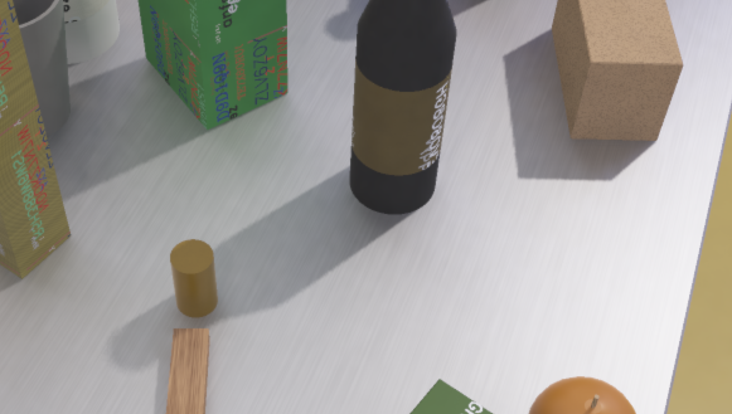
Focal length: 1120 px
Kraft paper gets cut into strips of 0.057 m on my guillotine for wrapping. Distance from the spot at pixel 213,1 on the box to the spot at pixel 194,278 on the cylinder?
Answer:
0.185 m
